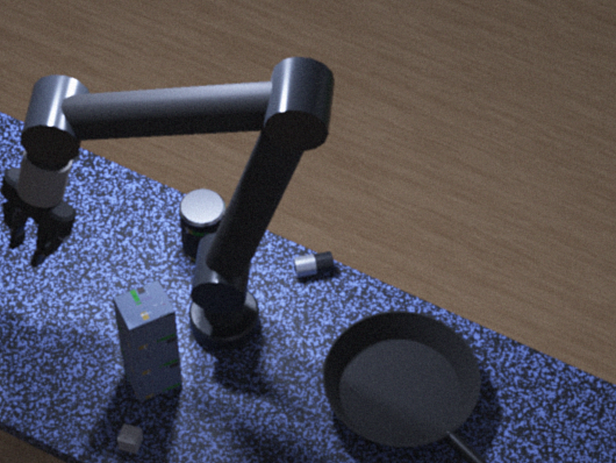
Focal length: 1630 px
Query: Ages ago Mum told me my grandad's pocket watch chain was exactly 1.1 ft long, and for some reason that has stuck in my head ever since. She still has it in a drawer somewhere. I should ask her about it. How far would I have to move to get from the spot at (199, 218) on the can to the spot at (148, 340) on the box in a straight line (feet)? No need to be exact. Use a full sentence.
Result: The 3D distance between the spot at (199, 218) on the can and the spot at (148, 340) on the box comes to 1 ft.
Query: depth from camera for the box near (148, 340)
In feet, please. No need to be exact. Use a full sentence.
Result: Seen from the camera, the box near (148, 340) lies at a depth of 8 ft.
